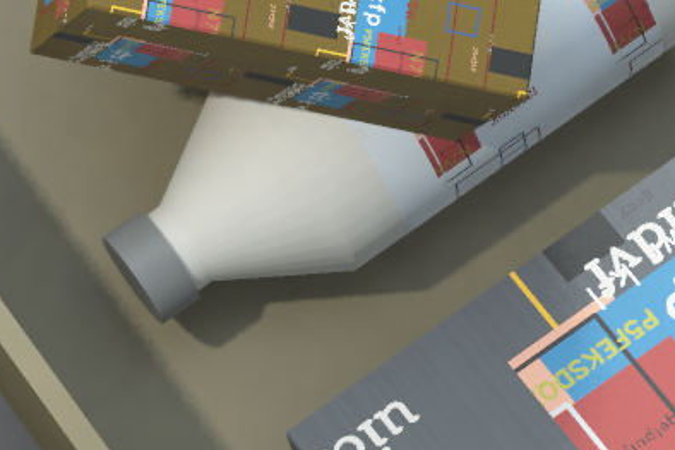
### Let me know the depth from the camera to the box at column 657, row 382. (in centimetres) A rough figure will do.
150 cm

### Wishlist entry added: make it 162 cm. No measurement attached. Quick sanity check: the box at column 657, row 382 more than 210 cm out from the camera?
No

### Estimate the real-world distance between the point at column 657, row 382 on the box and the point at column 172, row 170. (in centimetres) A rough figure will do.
16 cm

